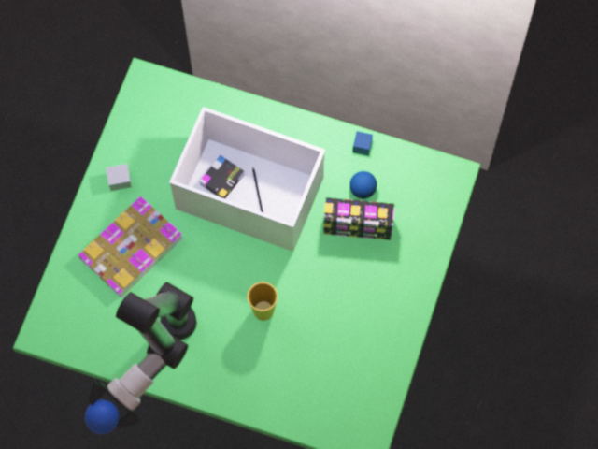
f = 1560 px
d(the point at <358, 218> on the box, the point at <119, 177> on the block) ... 0.58 m
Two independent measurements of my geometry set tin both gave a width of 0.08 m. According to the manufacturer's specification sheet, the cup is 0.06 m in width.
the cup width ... 0.06 m
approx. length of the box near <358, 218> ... 0.15 m
